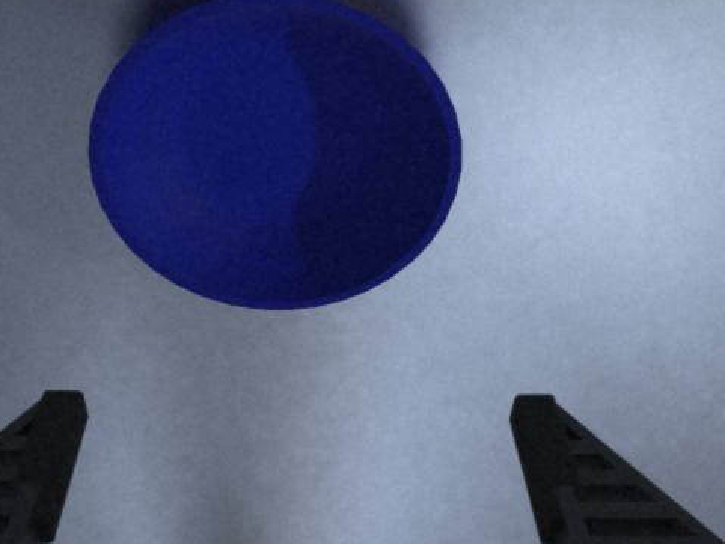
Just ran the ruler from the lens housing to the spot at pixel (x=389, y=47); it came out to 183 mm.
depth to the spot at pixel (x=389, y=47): 183 mm
